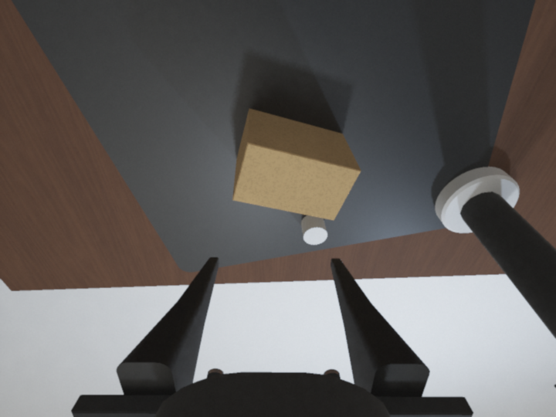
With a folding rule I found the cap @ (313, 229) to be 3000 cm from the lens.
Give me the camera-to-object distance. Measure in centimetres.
About 36.9 cm, going by the photo. Is 3000 cm a typo?
